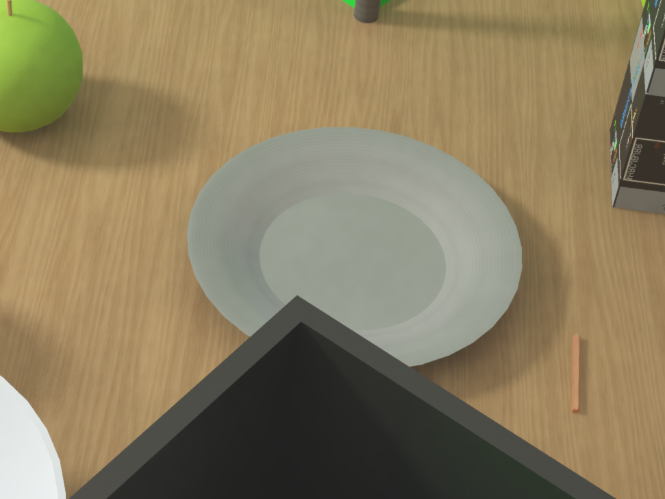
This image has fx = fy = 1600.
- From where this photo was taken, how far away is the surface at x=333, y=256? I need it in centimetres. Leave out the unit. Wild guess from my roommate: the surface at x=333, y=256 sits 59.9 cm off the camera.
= 80.8
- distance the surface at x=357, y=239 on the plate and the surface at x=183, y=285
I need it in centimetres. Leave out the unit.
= 9.3
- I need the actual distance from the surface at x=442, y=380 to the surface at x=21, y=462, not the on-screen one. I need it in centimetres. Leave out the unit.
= 21.2
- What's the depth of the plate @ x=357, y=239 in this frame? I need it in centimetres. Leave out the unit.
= 81.7
